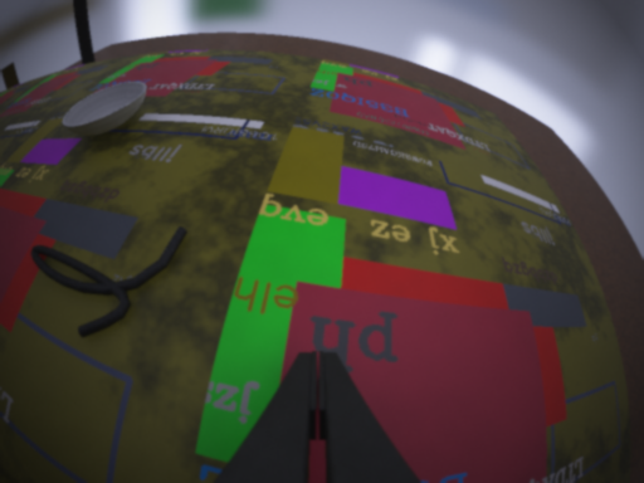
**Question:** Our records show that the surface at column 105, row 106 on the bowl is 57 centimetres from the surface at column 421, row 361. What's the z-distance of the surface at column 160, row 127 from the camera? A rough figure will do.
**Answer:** 31 centimetres

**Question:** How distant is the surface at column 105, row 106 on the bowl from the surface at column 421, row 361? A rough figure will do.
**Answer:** 57 centimetres

